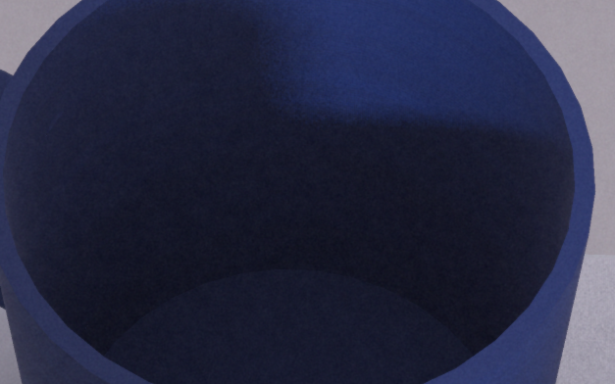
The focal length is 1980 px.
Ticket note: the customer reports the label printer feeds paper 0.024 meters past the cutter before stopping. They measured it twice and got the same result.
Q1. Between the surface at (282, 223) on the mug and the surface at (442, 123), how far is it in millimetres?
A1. Roughly 53 mm

